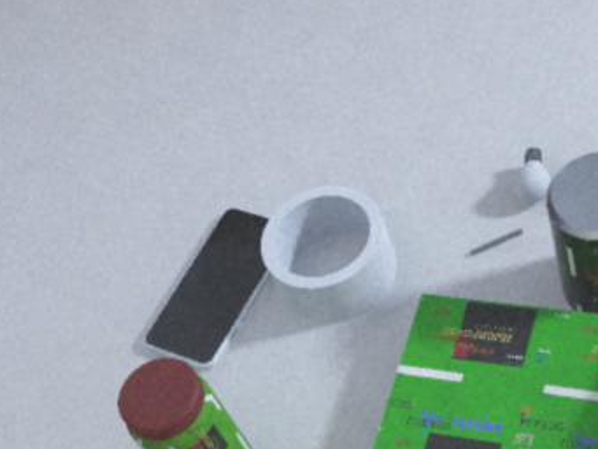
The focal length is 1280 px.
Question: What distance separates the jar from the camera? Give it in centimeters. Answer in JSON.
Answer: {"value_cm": 82.9}

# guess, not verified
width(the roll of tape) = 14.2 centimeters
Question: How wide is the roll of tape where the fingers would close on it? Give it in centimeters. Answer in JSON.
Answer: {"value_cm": 9.2}

